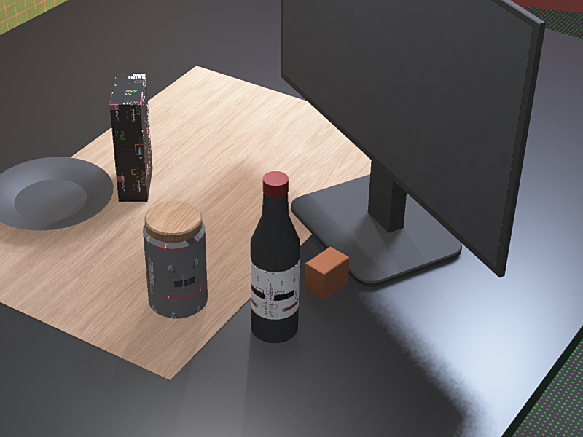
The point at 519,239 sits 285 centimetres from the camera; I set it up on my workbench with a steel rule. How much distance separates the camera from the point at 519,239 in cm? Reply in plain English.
It's 285 centimetres away.

